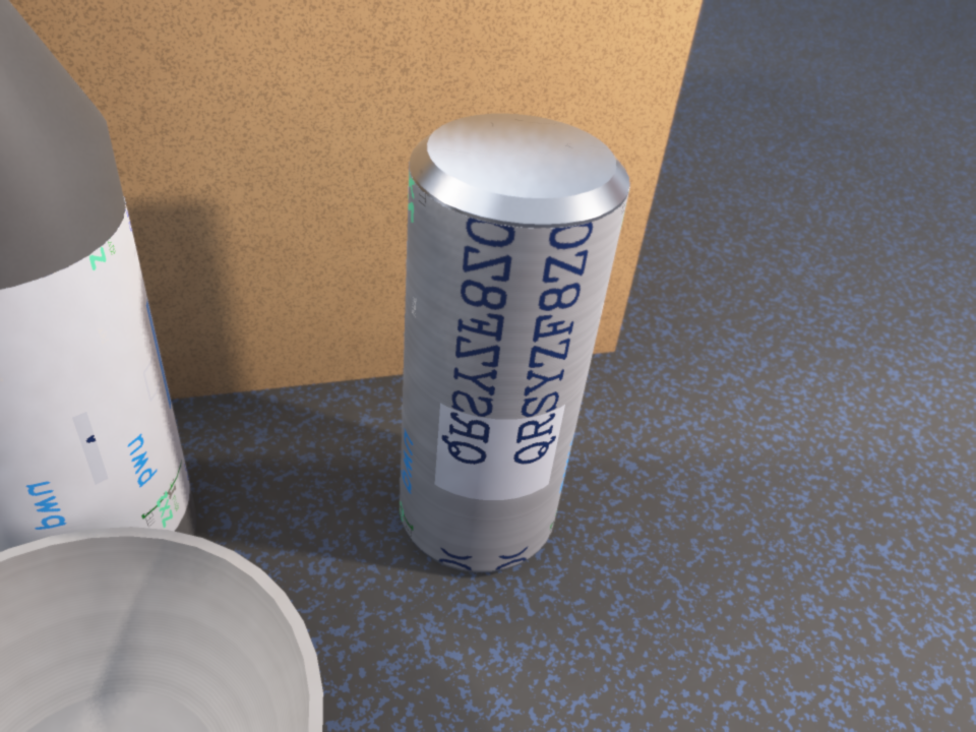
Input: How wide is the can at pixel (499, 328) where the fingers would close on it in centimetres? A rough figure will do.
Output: Maybe 5 centimetres.
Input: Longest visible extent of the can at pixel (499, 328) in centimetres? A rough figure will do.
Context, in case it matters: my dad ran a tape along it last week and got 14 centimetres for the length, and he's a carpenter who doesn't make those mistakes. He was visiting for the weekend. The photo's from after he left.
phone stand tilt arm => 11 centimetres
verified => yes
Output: It's 14 centimetres long.
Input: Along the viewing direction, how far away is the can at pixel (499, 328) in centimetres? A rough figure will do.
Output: That's 19 centimetres.
